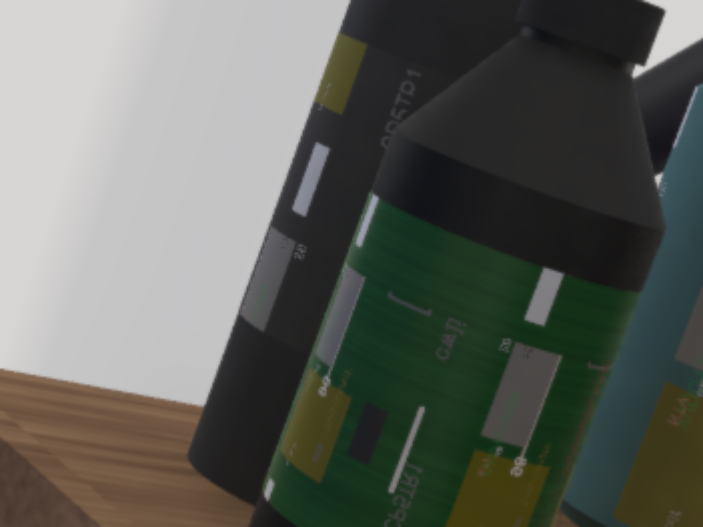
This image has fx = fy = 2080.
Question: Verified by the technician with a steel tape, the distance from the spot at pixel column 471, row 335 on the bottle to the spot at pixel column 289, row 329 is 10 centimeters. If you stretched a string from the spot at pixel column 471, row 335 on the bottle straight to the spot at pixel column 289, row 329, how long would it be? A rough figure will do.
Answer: 10 centimeters

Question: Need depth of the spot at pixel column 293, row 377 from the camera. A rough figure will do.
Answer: About 59 centimeters

